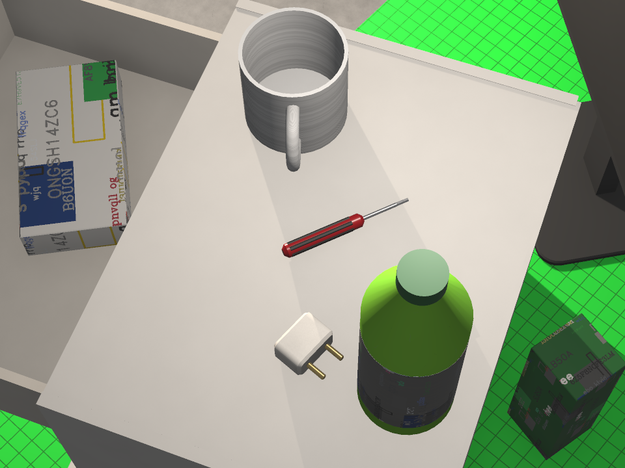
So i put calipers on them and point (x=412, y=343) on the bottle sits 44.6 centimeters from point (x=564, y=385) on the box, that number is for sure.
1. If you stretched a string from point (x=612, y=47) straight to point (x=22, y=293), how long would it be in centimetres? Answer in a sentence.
The segment joining point (x=612, y=47) and point (x=22, y=293) has a length of 58.9cm.
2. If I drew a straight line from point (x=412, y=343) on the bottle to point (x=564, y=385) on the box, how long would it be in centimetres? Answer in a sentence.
From point (x=412, y=343) on the bottle to point (x=564, y=385) on the box it is 44.6cm.
